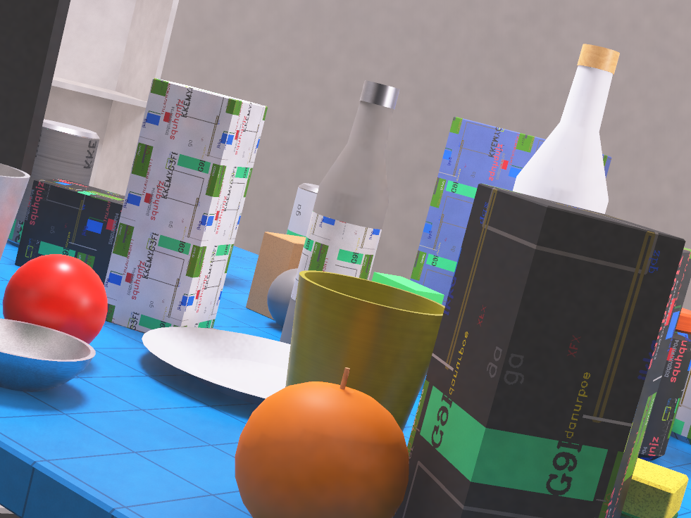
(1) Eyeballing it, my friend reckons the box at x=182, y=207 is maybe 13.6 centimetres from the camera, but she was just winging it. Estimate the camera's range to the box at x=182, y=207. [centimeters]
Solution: 92
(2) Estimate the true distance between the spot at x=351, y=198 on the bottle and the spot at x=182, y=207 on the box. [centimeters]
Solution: 14.8
